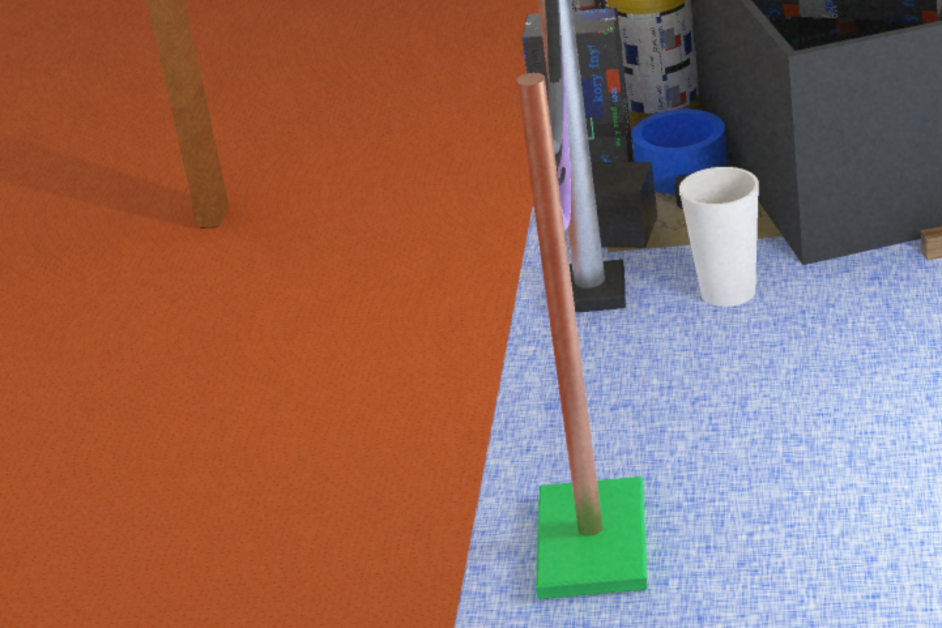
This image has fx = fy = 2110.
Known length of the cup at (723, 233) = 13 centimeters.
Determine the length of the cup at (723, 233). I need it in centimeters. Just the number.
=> 13
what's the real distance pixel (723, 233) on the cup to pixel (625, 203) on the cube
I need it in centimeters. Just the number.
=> 17
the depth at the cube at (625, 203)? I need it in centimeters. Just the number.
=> 208
